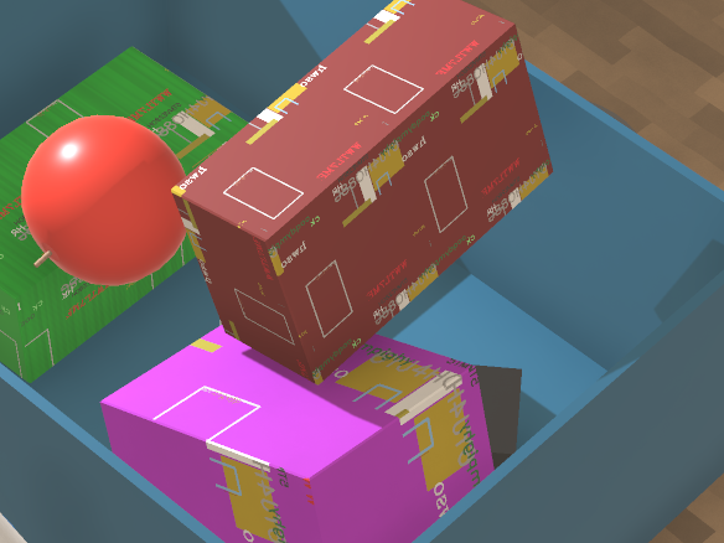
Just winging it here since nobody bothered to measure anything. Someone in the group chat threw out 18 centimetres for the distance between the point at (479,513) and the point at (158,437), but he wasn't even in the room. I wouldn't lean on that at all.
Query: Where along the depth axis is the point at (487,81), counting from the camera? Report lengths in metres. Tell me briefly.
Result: Maybe 1.33 m.
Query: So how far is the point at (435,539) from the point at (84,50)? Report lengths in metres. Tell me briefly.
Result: Around 0.44 m, point to point.
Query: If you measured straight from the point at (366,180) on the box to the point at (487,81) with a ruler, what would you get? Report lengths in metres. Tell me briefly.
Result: Approximately 0.08 m.
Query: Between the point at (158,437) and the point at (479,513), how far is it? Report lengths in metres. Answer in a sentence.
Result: It comes to 0.16 m.
